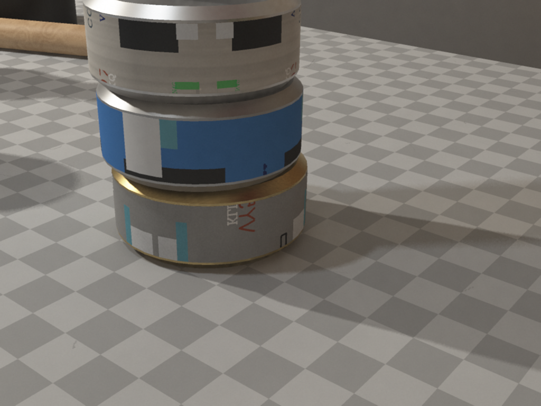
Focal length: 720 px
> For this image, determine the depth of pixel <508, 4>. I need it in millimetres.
3057 millimeters
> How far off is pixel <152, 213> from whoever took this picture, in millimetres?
286 millimeters
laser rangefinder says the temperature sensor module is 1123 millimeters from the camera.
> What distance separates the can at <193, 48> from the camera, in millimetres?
251 millimeters
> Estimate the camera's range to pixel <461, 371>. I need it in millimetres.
238 millimeters
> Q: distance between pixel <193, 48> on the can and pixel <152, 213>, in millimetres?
70 millimeters
